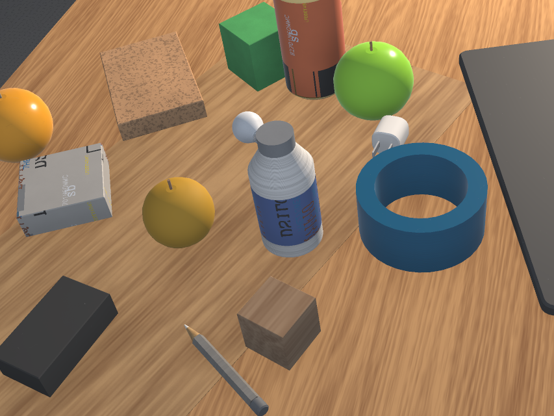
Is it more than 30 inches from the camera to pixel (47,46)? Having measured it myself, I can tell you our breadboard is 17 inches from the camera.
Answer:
Yes.
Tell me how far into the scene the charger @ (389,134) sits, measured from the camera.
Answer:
Around 29.1 inches.
